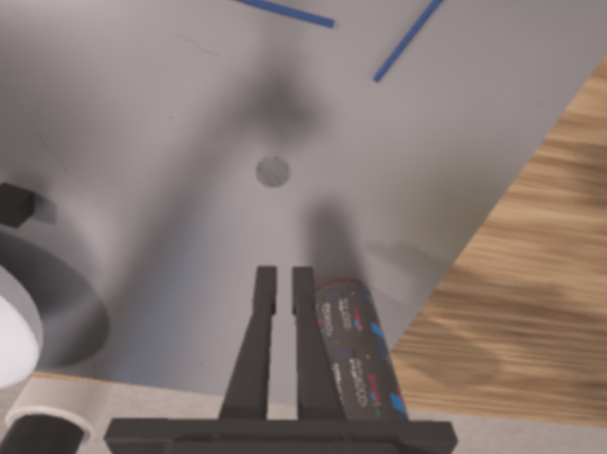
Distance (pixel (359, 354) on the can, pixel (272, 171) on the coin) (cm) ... 13
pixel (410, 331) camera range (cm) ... 32
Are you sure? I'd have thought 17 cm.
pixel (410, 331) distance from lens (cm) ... 32
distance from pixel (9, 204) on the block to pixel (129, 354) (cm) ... 18
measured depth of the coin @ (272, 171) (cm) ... 22
